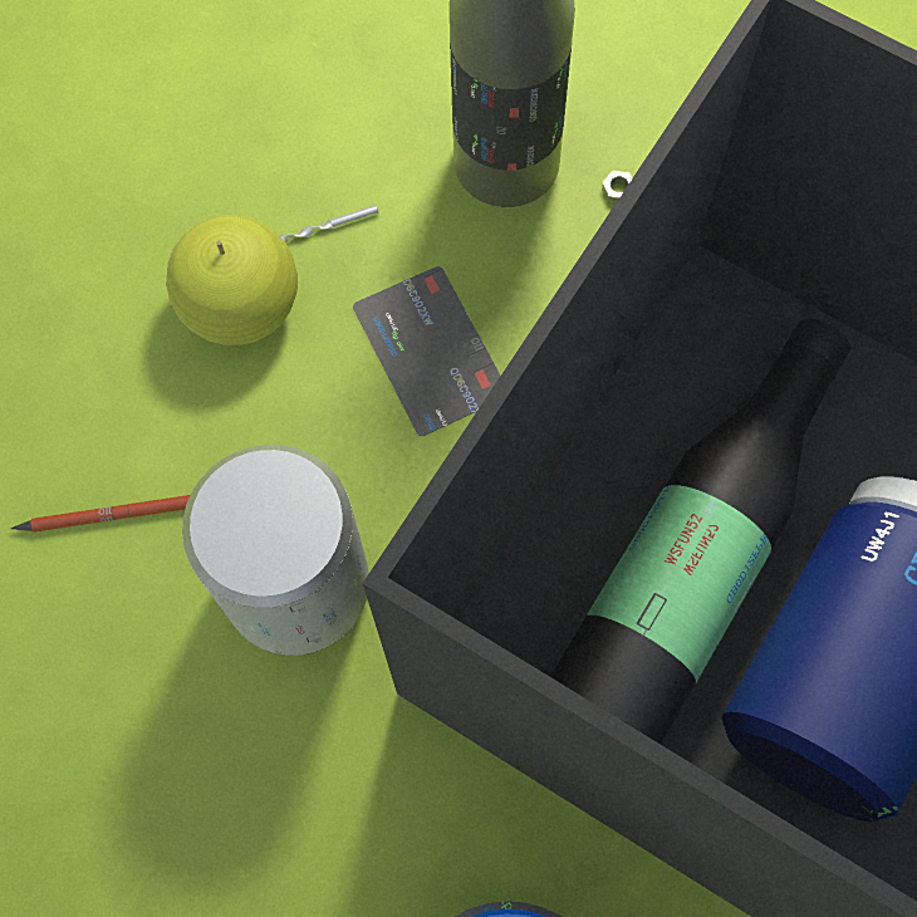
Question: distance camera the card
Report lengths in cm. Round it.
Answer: 77 cm

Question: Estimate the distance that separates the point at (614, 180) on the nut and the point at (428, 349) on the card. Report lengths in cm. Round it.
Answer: 14 cm

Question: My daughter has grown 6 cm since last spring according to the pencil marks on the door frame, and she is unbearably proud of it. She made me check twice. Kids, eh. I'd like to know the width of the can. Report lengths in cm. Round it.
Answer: 7 cm

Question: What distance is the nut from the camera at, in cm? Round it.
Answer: 80 cm

